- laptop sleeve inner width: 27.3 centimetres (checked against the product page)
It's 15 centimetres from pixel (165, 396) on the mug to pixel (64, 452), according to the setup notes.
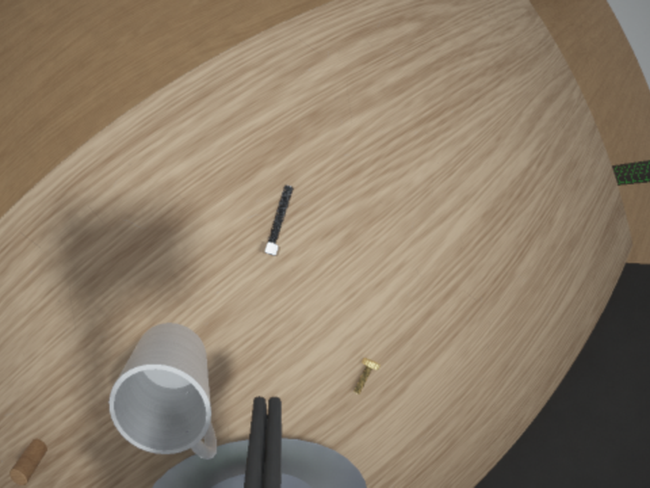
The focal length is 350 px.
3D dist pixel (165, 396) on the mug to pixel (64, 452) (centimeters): 15
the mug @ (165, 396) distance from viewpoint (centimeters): 26
